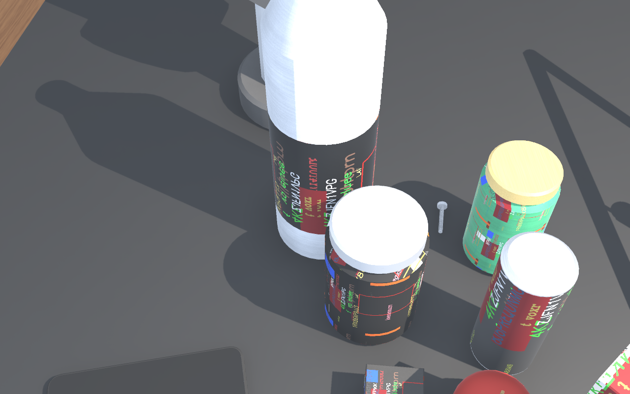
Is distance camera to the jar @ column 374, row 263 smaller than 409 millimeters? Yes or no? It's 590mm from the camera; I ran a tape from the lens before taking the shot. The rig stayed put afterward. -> No.
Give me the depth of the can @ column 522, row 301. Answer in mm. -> 574
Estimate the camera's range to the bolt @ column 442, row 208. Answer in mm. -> 803
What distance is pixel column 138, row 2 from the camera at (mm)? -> 1061
